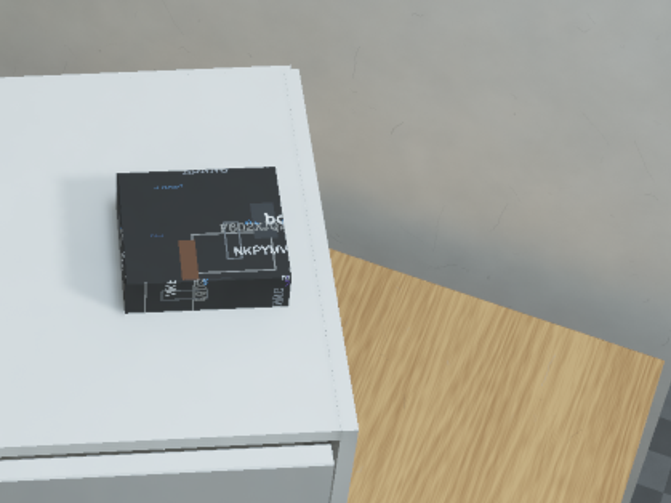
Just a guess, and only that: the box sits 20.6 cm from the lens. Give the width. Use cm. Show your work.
Distance from the camera ≈ 109.8 cm
Opposite edges: (119, 243), (284, 236)
Apparent size = √((284 - 119)² + (243 - 236)²) = 165 px
Focal length ≈ 2170 px
Actual size = distance from the camera · apparent size / focal length = 109.8 · 165 / 2170 = 8.3 cm
